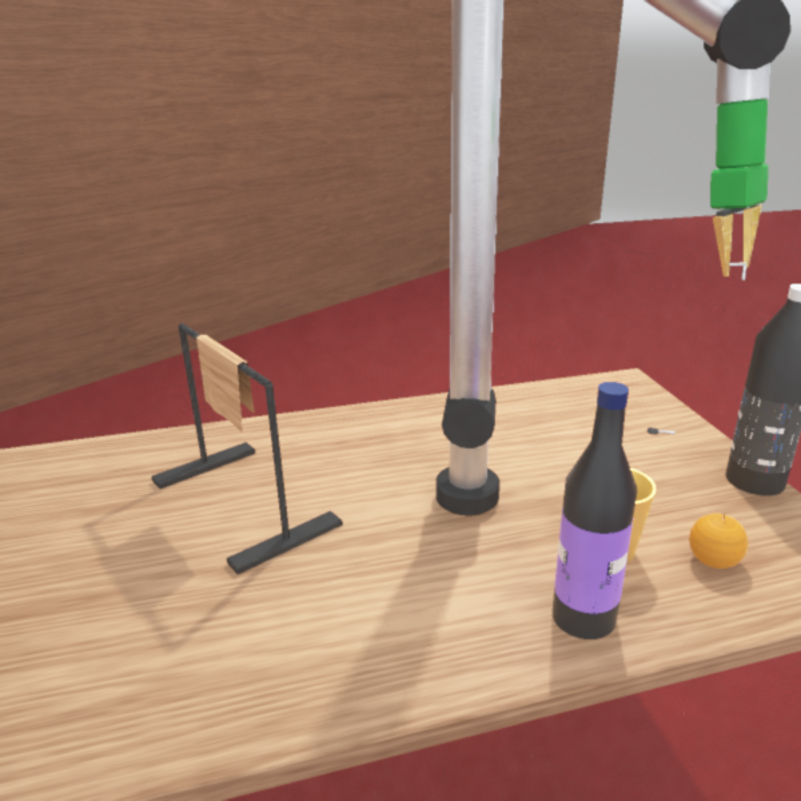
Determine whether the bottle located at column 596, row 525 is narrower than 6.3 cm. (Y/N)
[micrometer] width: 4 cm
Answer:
Y
